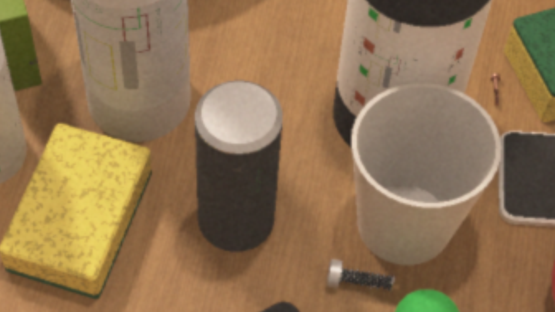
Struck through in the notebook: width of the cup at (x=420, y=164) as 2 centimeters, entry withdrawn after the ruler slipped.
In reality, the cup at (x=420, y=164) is 9 centimeters wide.
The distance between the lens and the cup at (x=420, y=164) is 86 centimeters.
